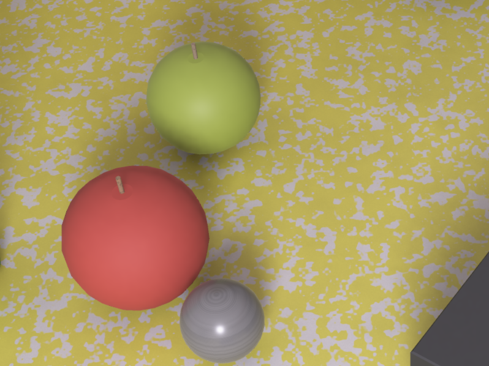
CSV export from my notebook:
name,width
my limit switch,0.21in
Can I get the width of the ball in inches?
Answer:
The width of the ball is 1.6in.
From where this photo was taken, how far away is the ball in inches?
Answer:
The ball sits 20.6in from the camera.
